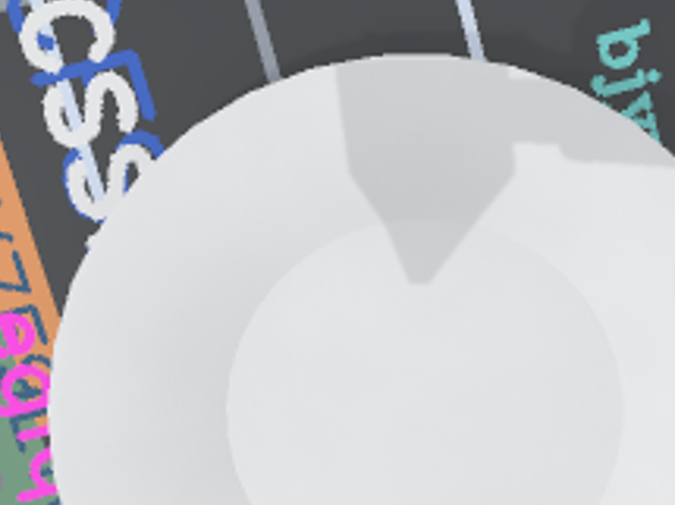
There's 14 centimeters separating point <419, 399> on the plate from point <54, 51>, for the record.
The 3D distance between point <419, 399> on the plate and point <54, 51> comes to 14 centimeters.
